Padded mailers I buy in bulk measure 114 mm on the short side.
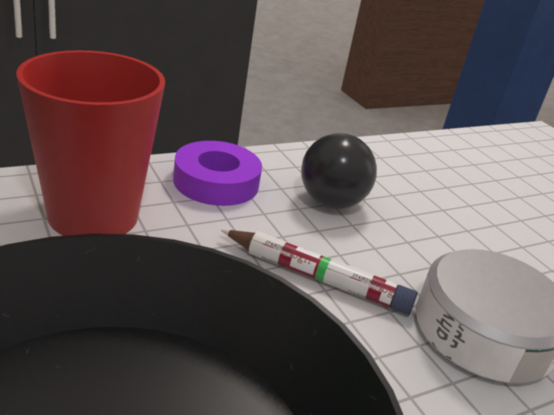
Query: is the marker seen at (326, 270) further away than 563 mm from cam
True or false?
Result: false
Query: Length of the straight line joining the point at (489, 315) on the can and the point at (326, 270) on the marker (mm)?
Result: 99 mm
